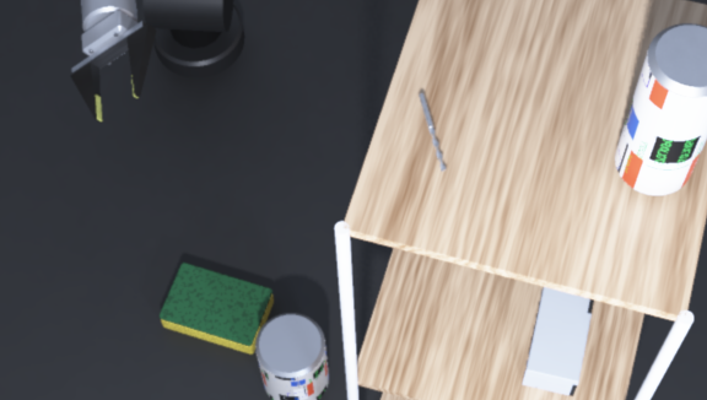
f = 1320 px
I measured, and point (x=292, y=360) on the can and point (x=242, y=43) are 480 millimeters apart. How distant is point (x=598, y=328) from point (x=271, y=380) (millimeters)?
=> It comes to 387 millimeters.
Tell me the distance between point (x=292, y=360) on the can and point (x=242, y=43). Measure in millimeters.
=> 480 millimeters
